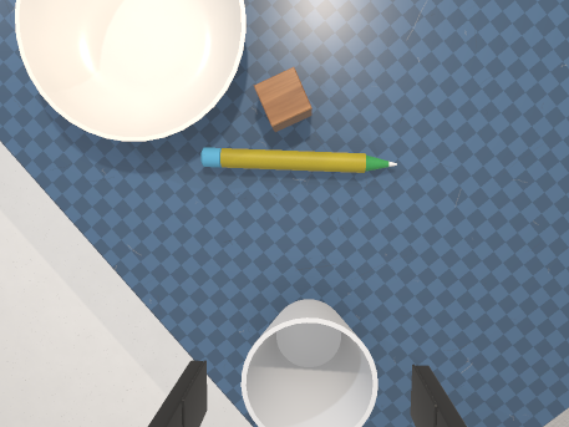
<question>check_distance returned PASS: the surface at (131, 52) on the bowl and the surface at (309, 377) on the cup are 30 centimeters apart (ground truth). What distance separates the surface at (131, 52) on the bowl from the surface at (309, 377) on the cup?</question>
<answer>30 centimeters</answer>
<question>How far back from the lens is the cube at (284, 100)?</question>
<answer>29.9 centimeters</answer>
